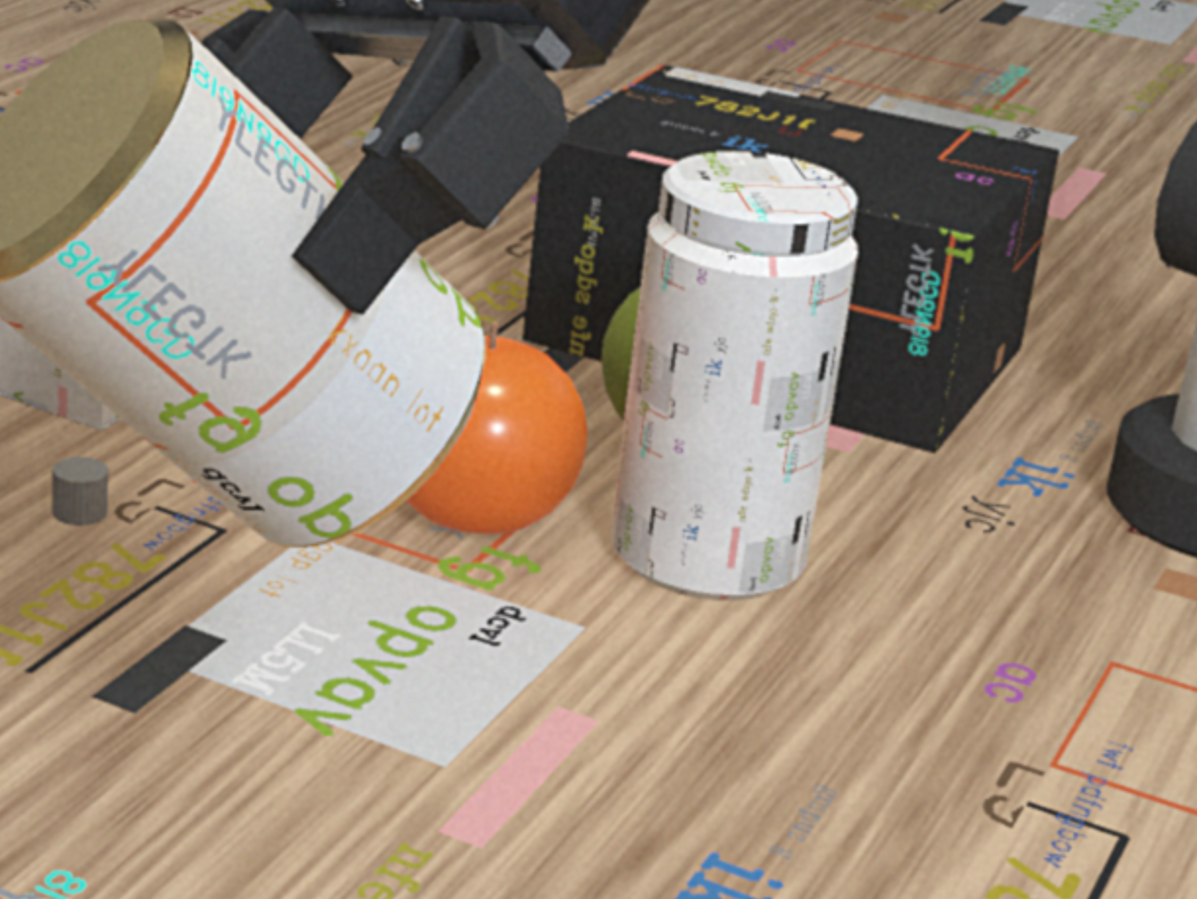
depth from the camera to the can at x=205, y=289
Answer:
521 mm.
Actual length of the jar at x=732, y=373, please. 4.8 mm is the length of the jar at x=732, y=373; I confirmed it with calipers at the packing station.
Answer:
4.8 mm can't be right. It looks like about 157 mm.
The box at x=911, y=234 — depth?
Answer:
975 mm.
